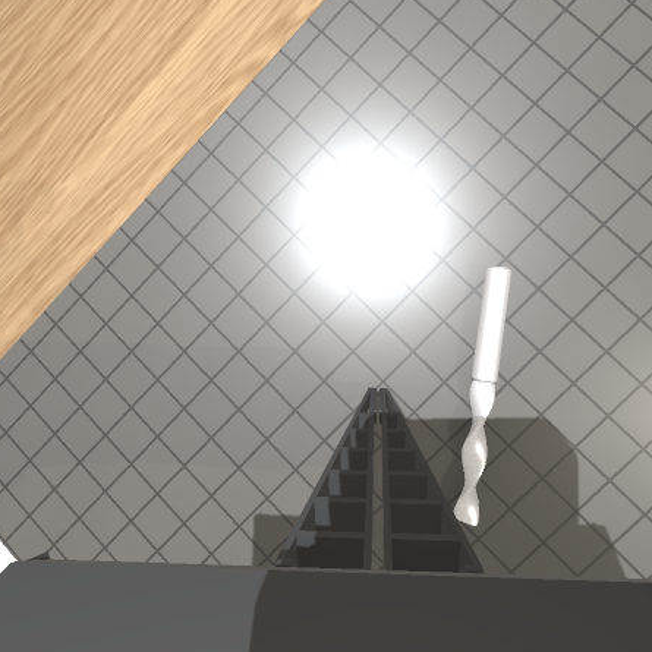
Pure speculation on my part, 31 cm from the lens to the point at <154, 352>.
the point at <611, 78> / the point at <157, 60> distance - 114.1 cm
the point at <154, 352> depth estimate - 19.7 cm
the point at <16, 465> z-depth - 21.2 cm
